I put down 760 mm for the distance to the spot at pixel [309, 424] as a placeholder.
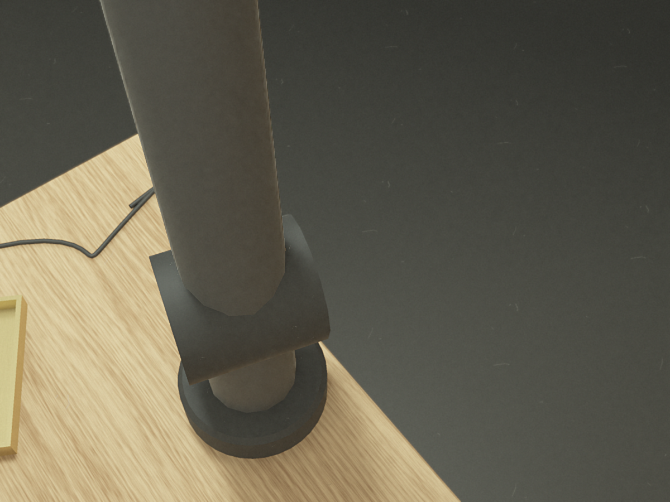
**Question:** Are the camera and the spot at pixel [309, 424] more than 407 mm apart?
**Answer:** yes

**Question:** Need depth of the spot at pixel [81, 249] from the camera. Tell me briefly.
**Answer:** 720 mm or so.

